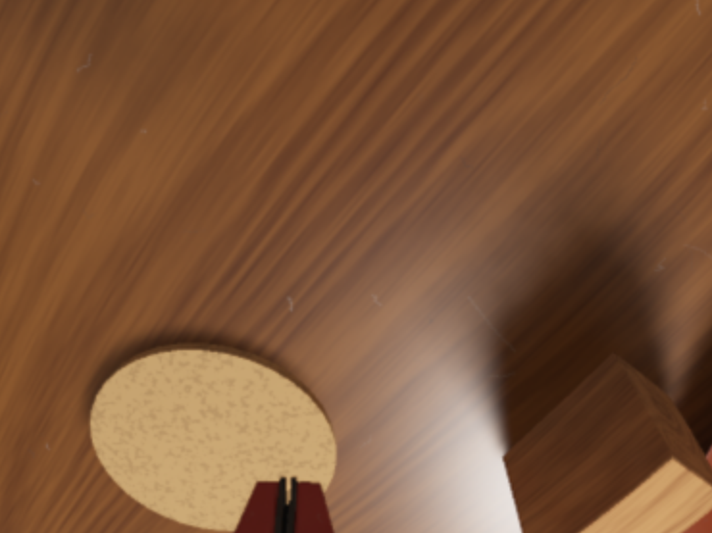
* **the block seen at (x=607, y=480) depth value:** 162 millimeters
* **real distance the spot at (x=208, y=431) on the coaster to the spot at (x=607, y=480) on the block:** 129 millimeters
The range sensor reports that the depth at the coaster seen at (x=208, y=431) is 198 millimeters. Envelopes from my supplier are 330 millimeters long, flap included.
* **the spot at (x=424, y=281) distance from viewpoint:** 178 millimeters
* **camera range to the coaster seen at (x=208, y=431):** 198 millimeters
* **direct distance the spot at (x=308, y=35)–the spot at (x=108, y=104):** 56 millimeters
